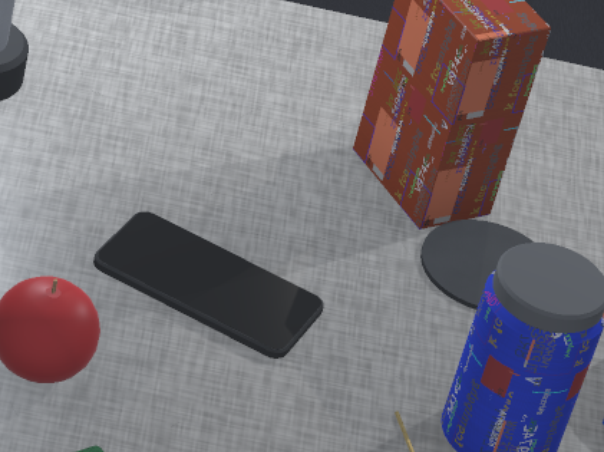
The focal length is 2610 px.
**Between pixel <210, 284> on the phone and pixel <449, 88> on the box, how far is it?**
0.22 m

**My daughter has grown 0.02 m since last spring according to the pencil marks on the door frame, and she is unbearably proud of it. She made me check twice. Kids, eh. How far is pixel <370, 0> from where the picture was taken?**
Its depth is about 3.68 m.

